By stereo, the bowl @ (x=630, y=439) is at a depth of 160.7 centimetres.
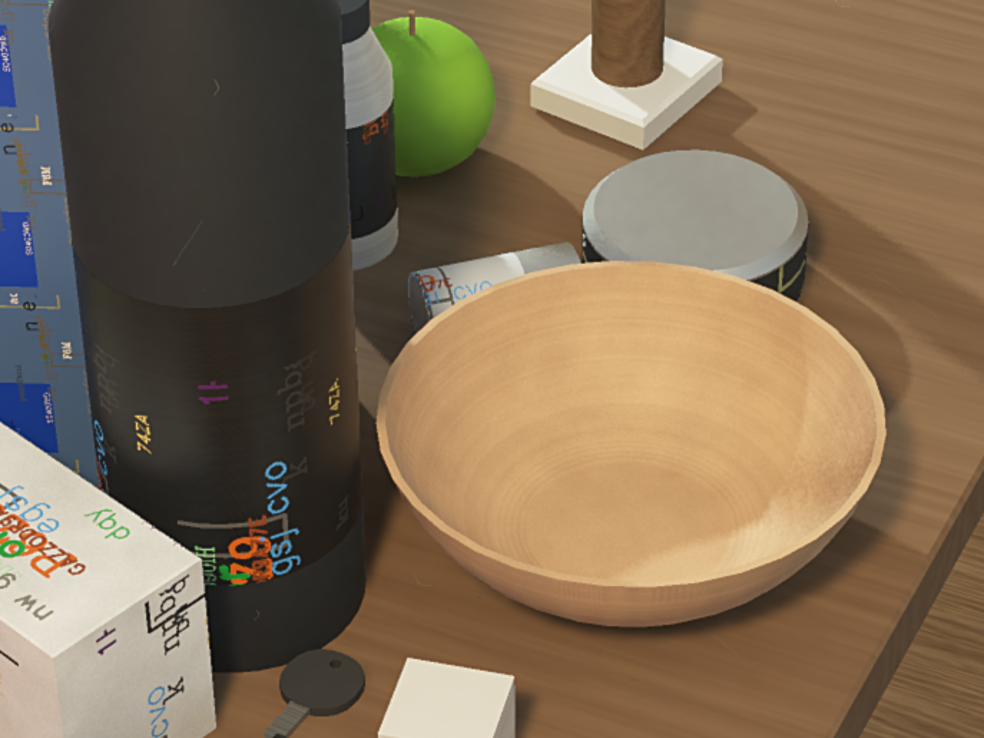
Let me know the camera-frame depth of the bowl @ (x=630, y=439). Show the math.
Depth ≈ 160.7 cm (from the question)
Answer: 160.7 cm
